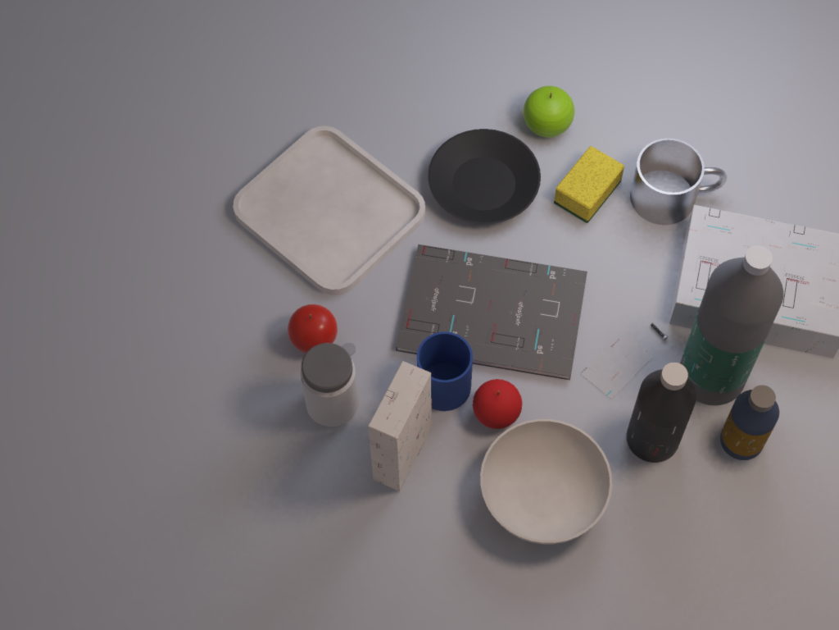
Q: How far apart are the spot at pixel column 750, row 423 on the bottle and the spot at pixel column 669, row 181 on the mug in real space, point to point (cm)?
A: ~42 centimeters
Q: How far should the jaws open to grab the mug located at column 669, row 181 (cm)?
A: ~12 centimeters
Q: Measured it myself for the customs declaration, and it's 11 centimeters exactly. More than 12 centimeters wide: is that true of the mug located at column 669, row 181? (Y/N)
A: N
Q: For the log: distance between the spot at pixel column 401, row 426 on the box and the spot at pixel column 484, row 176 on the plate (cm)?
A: ~47 centimeters
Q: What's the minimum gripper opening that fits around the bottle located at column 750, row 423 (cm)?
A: ~5 centimeters
